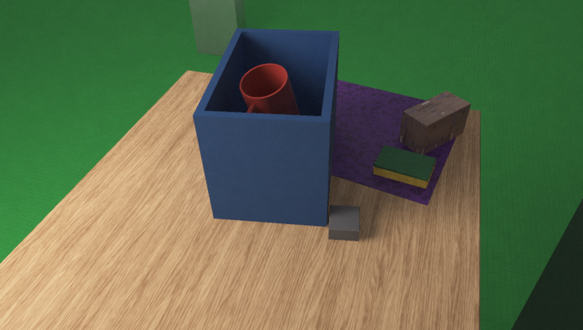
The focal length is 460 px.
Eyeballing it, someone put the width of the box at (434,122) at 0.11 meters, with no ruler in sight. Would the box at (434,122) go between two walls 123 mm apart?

Yes

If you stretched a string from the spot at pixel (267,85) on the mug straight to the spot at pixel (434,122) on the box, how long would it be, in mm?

Approx. 331 mm

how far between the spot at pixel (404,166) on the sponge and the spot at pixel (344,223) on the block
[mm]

Approx. 188 mm

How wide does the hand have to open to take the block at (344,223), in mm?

Approx. 49 mm

